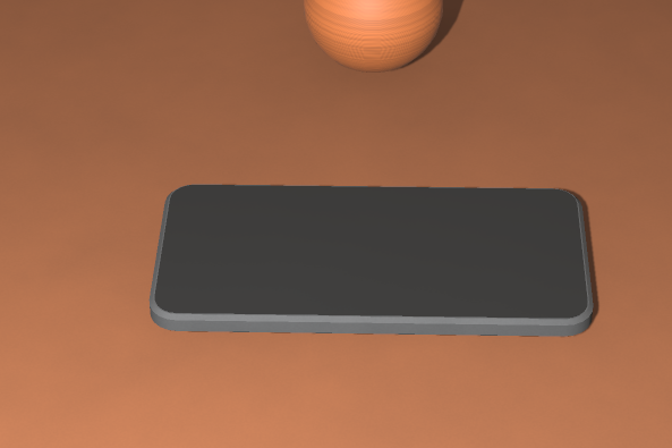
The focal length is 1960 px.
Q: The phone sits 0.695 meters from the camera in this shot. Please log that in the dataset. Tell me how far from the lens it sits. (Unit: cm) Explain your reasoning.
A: Depth ≈ 69.5 cm (your figure)
Answer: 69.5 cm
